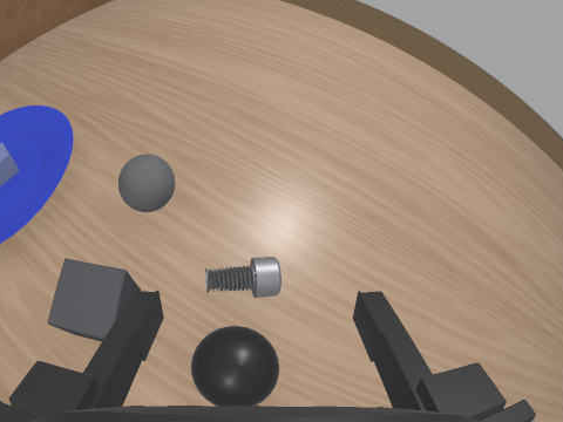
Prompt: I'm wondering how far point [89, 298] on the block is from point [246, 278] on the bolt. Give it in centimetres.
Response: 11.2 cm

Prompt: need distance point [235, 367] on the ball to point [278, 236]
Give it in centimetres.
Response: 13.4 cm

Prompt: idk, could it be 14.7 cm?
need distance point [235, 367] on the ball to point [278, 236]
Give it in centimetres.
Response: 13.4 cm

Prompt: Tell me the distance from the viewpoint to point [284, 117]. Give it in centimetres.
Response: 35 cm

